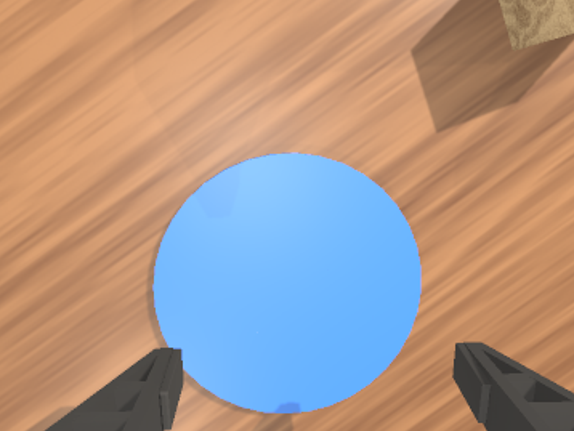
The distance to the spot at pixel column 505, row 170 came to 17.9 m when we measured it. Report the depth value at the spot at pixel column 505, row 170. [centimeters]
I think there's been a mix-up: it looks like 17.9 centimeters, not 17.9 m.

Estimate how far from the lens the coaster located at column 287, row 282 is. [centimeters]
17.4 centimeters.

